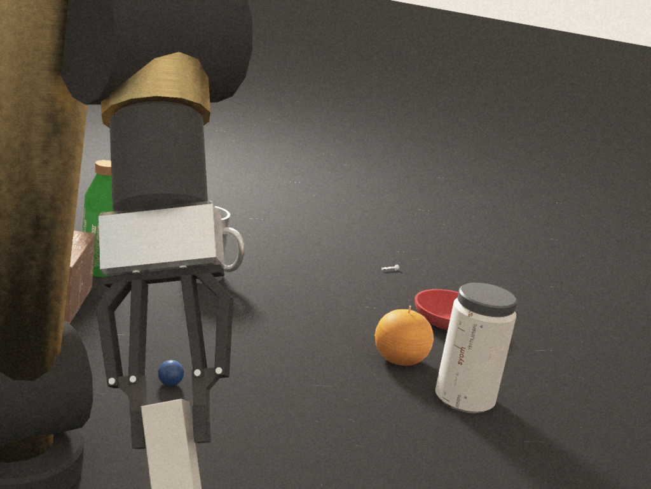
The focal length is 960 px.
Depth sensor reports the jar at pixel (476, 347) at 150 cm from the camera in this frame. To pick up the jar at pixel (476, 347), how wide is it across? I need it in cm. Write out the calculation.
Depth ≈ 150.0 cm (as stated)
Edges: (446, 340), (506, 355)
Span in pixels = sqrt((506 - 446)^2 + (355 - 340)^2) = 62 px
True span = depth * span in pixels / focal length = 150.0 * 62 / 960 = 9.7 cm
